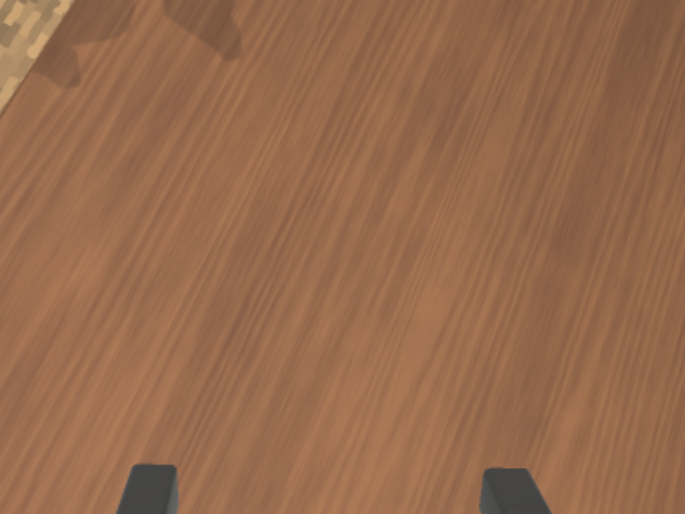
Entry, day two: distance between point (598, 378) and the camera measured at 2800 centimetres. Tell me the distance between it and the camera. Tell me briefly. About 40.7 centimetres, going by the photo. Is 2800 centimetres a typo?
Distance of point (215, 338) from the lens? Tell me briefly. About 32.2 centimetres from the camera.
